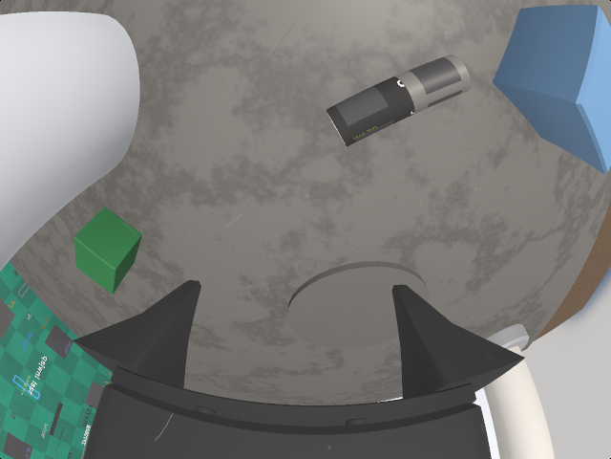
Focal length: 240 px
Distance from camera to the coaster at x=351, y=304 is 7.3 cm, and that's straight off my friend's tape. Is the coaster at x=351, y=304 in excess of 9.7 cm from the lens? No
